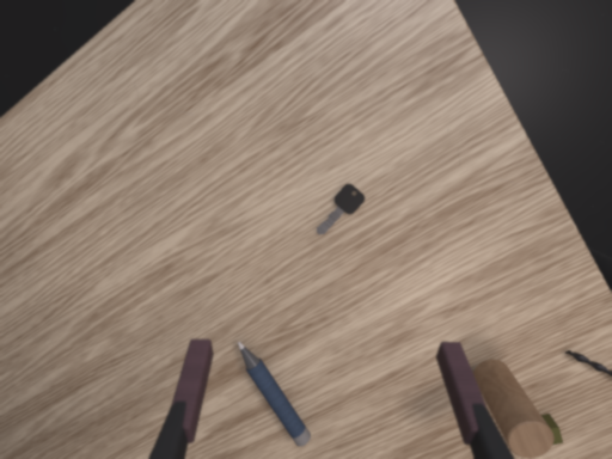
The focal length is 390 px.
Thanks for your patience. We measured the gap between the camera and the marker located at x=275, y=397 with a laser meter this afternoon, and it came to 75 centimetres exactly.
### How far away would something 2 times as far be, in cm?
150

